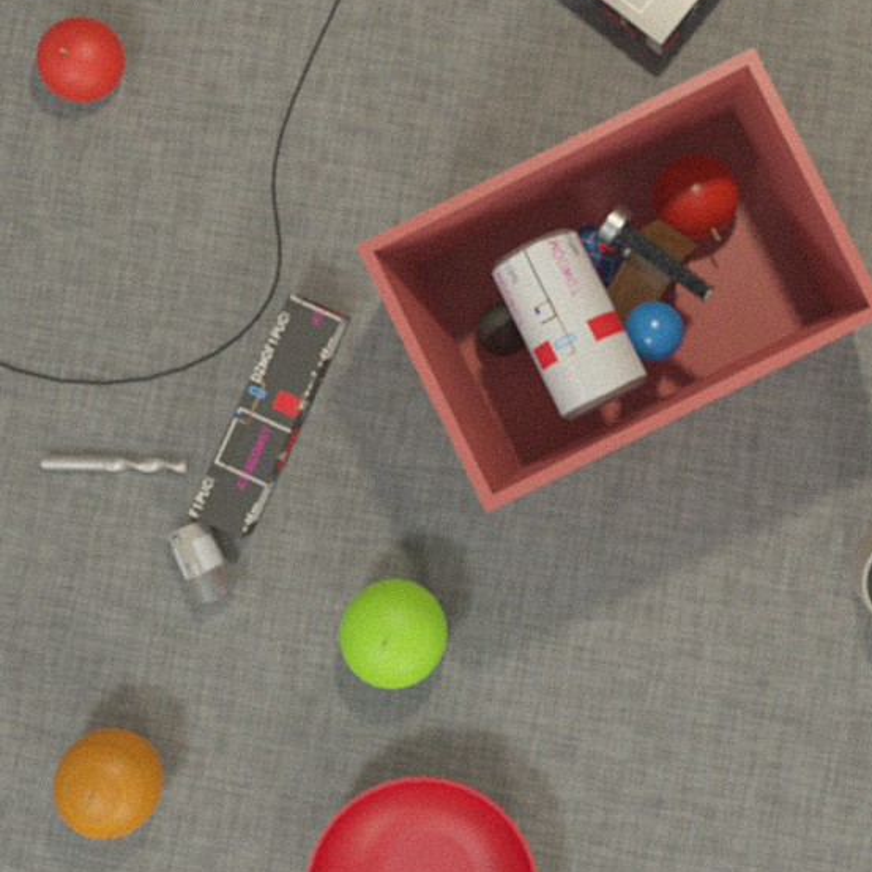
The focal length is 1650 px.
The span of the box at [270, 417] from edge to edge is 2 inches.
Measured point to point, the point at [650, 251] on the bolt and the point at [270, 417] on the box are 13.5 inches apart.
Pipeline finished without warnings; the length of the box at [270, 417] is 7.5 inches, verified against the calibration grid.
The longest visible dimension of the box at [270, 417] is 7.5 inches.
